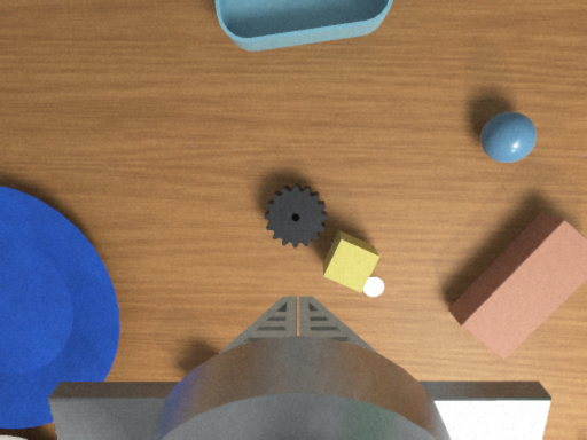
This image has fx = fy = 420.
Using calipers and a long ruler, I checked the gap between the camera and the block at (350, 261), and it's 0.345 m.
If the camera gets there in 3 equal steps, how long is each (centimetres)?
11.5

